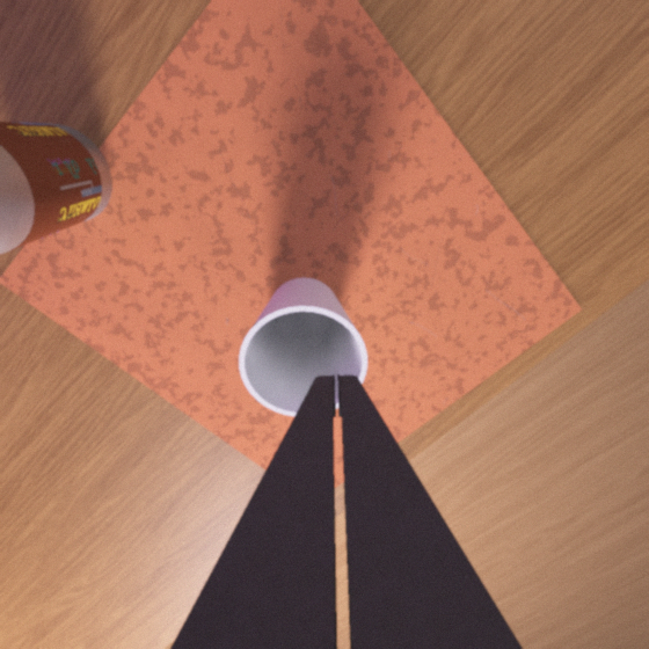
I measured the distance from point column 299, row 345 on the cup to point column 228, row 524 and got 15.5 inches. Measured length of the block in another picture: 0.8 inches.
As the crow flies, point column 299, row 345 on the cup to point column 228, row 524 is 15.5 inches.
